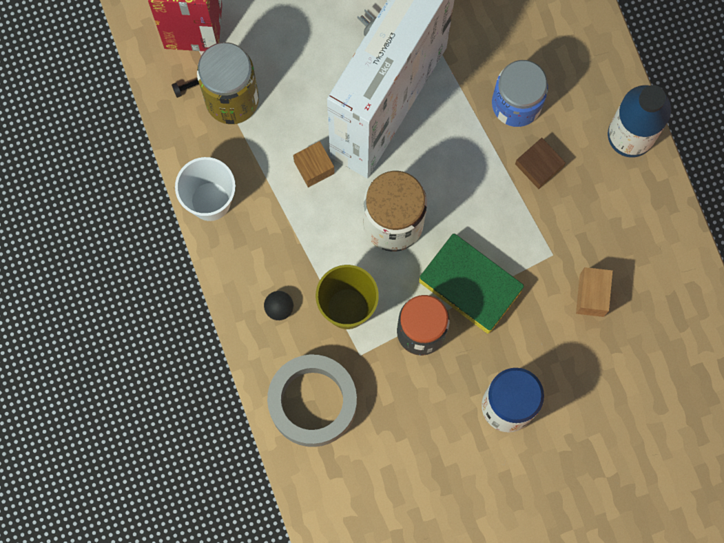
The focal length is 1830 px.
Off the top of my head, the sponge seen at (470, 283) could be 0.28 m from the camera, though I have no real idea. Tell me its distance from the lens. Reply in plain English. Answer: Measured from the camera, the sponge seen at (470, 283) is 2.27 m away.
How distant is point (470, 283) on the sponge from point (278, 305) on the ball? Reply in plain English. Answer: A string stretched from point (278, 305) on the ball to point (470, 283) on the sponge would measure 0.24 m.
